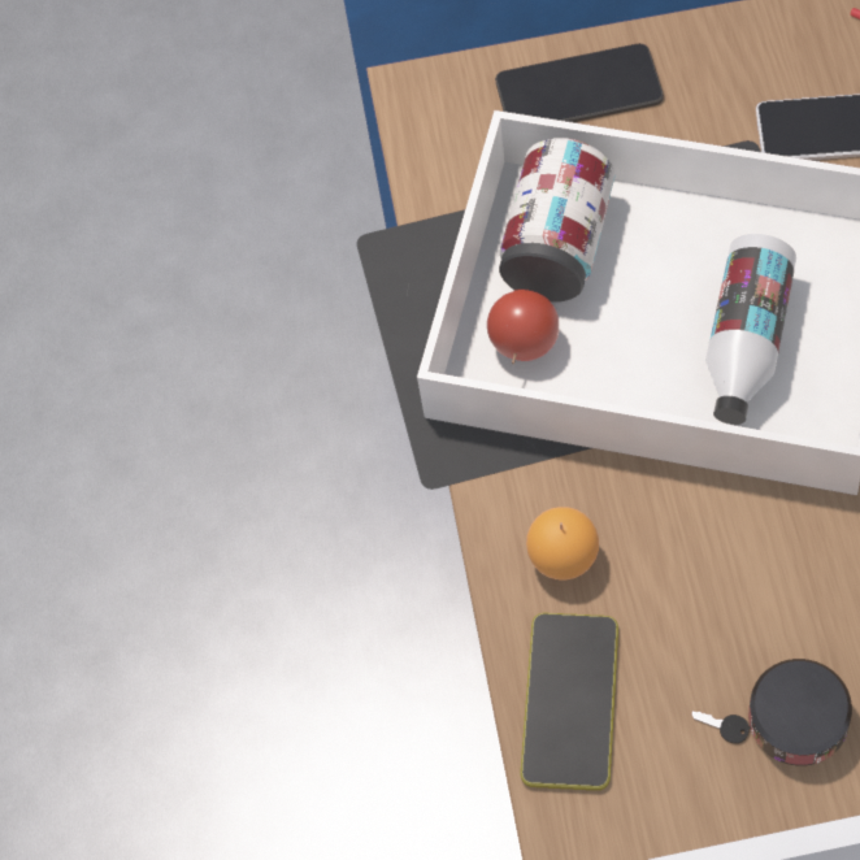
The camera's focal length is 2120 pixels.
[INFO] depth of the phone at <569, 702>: 1.8 m
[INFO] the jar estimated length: 0.15 m
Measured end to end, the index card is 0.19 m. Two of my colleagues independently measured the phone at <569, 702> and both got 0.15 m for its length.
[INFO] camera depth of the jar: 1.92 m
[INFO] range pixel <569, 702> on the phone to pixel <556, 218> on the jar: 0.44 m
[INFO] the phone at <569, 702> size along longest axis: 0.15 m
